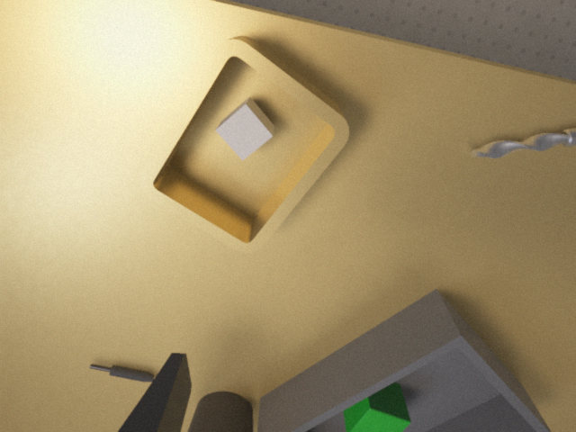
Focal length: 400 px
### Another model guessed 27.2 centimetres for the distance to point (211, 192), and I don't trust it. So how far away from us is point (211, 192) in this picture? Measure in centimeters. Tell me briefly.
Somewhere near 26.9 centimetres.

